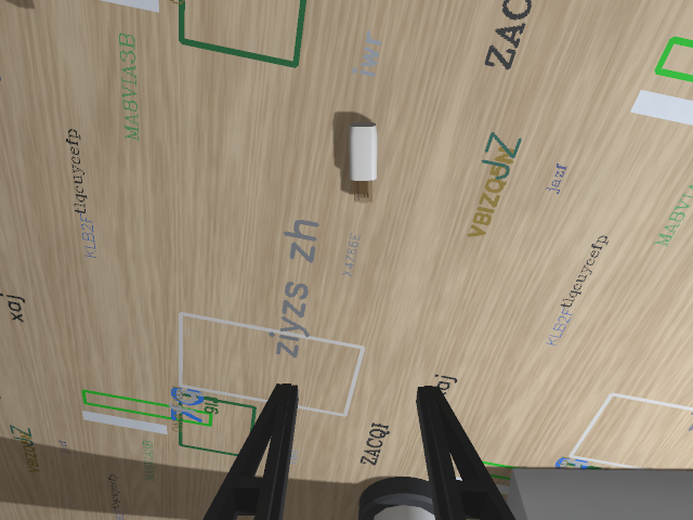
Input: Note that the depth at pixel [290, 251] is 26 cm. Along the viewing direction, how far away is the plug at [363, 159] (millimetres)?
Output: Approx. 219 mm
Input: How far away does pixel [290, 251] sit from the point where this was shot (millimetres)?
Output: 260 mm
